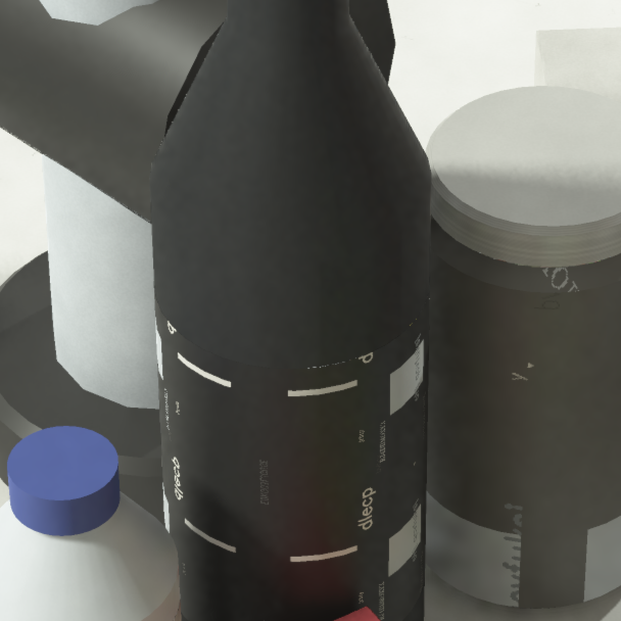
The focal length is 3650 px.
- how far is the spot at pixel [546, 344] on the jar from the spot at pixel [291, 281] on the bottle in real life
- About 114 millimeters.
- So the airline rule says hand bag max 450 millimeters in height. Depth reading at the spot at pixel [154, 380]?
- About 1132 millimeters.
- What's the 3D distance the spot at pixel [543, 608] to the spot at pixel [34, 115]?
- About 216 millimeters.
